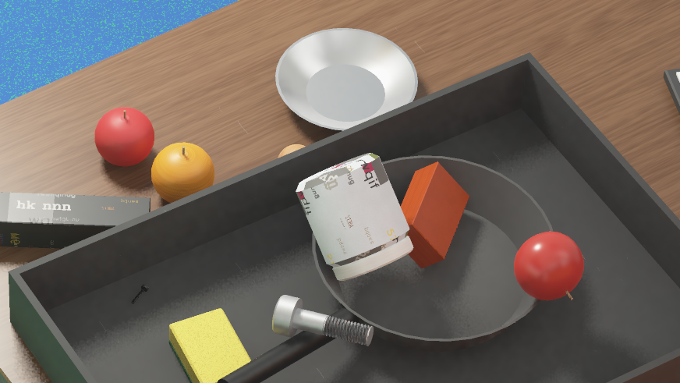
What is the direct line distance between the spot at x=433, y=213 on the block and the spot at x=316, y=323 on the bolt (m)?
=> Roughly 0.2 meters
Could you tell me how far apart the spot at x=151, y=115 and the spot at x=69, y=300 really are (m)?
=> Roughly 0.26 meters
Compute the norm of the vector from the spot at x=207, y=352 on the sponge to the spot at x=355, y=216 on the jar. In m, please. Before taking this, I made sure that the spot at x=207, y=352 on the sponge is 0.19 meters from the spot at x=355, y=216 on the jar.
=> 0.19 meters
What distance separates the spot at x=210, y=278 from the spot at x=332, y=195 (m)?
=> Roughly 0.17 meters
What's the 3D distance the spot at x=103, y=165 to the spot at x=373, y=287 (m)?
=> Roughly 0.31 meters
